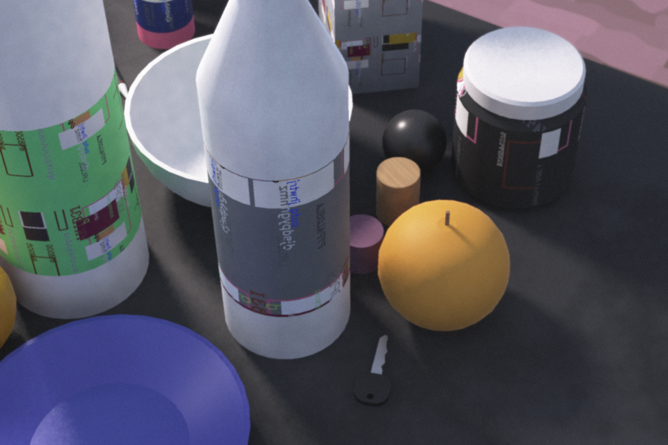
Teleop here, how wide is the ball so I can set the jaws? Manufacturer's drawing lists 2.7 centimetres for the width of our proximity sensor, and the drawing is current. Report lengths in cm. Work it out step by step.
Distance ≈ 82.5 cm
Endpoints: (386, 126), (444, 152)
Apparent size = √((444 - 386)² + (152 - 126)²) = 64 px
Focal length ≈ 1260 px
Physical size = distance × apparent size / focal length = 82.5 × 64 / 1260 = 4.2 cm
